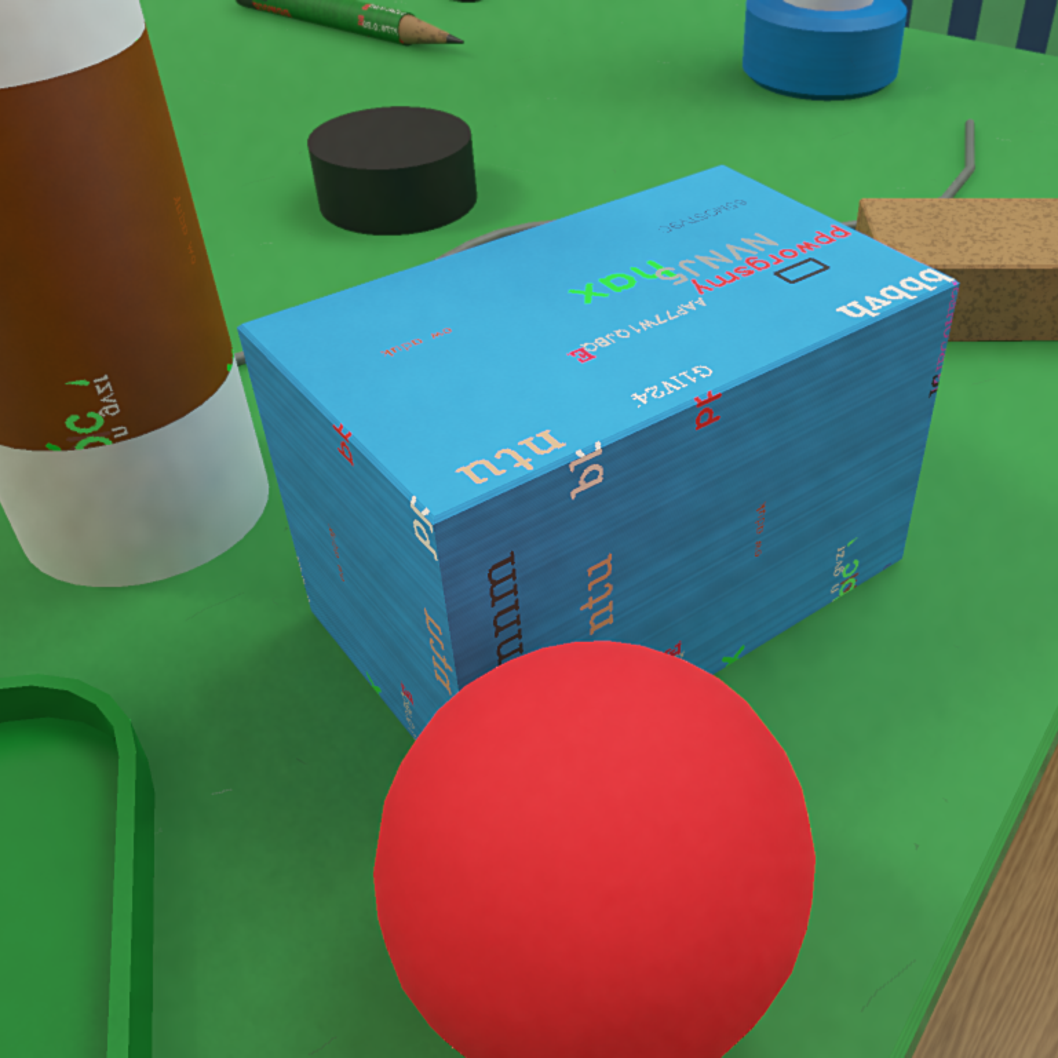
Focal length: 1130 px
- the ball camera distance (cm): 14.3
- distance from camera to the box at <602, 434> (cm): 18.6
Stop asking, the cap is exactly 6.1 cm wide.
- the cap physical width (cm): 6.1
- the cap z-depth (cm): 42.4
